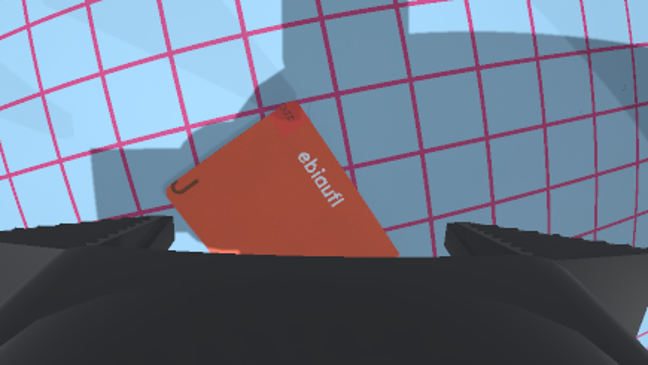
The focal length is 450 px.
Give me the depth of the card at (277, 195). 146 millimeters.
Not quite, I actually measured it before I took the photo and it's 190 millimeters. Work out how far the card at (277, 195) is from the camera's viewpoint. 190 millimeters.
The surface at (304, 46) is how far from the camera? 176 millimeters.
